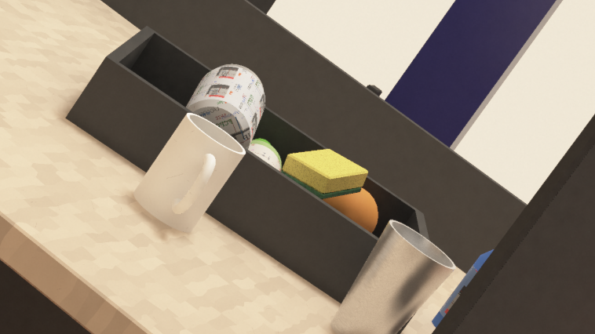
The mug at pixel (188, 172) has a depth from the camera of 1.33 m.
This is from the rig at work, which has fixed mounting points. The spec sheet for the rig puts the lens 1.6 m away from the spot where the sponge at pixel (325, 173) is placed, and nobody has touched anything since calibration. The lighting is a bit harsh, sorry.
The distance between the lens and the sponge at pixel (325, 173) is 1.6 m.
